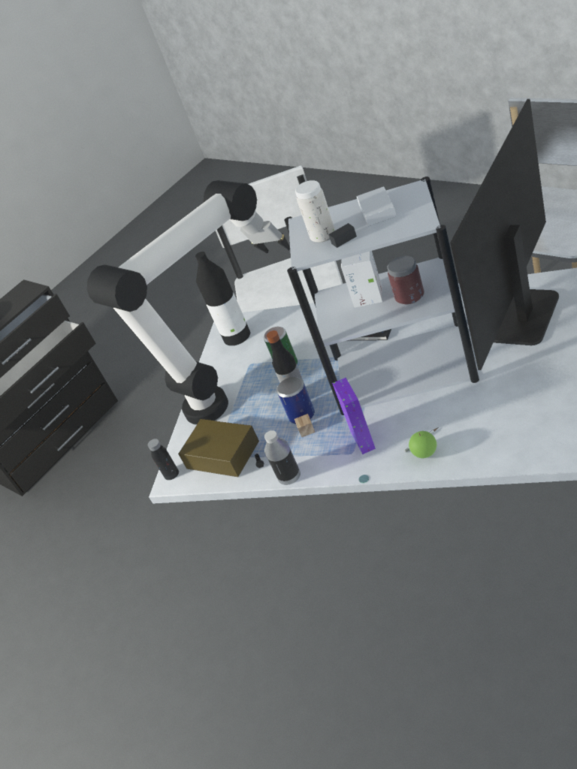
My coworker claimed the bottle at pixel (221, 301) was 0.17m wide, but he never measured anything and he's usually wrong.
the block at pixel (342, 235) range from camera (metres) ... 1.96
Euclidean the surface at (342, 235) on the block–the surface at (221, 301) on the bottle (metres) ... 0.65
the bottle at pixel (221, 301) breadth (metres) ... 0.09
